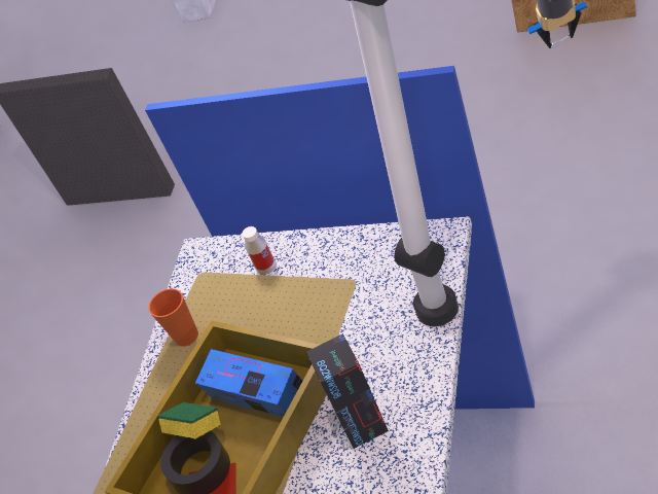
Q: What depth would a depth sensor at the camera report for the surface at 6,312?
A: 3.58 m
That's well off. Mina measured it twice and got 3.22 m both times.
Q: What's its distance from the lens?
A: 3.22 m
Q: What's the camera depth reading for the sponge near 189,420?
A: 1.55 m
